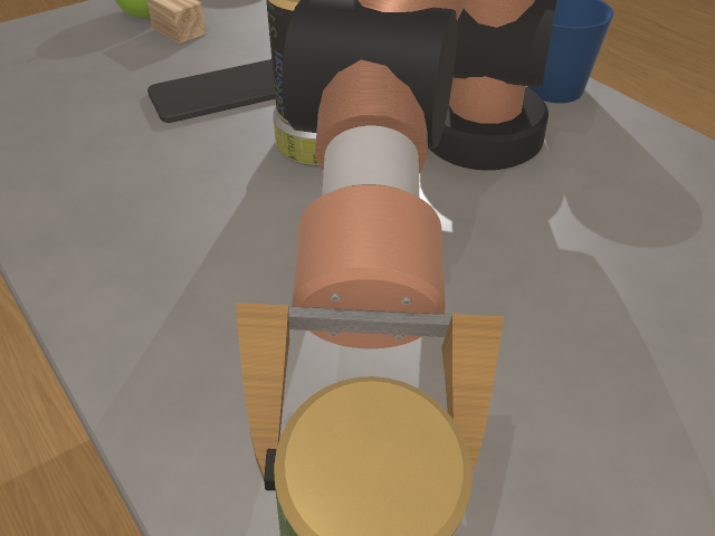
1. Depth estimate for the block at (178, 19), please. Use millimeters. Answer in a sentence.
The camera depth at the block at (178, 19) is 824 millimetres.
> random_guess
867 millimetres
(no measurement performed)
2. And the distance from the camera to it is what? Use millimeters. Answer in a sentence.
Along the camera's viewing axis, the block at (178, 19) is 824 millimetres out.
